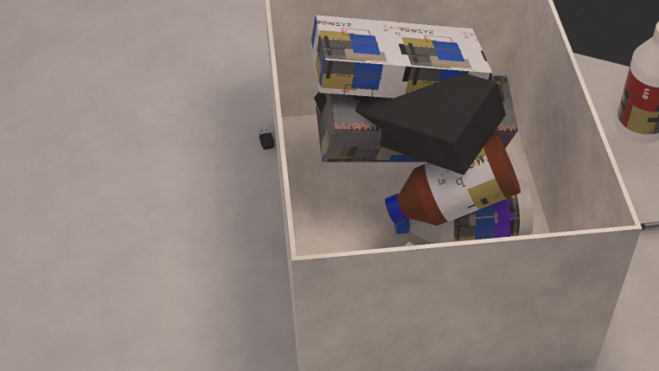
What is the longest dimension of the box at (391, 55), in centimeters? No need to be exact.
about 18 cm

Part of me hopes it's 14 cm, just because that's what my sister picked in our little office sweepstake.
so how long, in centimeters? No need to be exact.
about 18 cm

